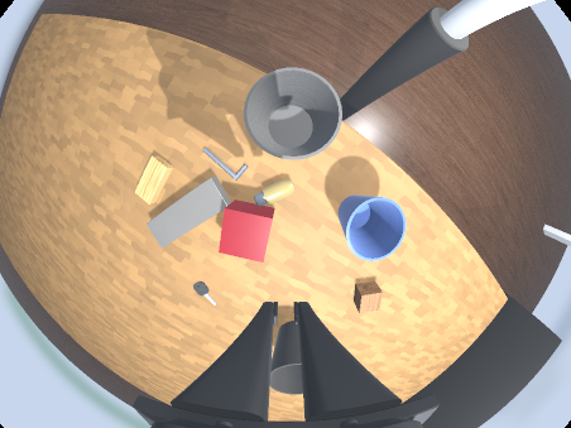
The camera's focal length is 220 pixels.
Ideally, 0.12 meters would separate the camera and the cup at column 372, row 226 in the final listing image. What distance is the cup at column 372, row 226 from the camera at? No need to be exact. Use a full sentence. The range from the camera to the cup at column 372, row 226 is 0.26 meters.
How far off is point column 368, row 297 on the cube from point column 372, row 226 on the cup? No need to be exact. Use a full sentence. The 3D distance between point column 372, row 226 on the cup and point column 368, row 297 on the cube comes to 0.1 meters.
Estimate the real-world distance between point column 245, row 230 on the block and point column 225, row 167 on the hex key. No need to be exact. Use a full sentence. The distance from point column 245, row 230 on the block to point column 225, row 167 on the hex key is 0.09 meters.
